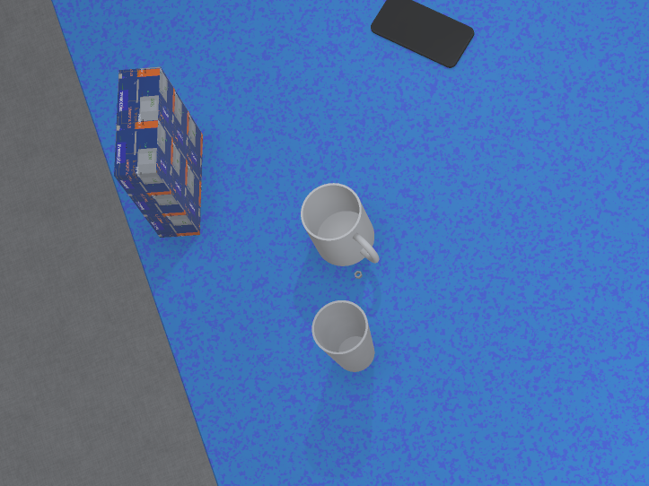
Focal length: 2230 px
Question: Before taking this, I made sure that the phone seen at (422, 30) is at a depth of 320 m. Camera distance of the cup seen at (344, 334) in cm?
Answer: 306 cm

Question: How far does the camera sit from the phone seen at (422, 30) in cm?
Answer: 320 m can't be right. It looks like about 321 cm.

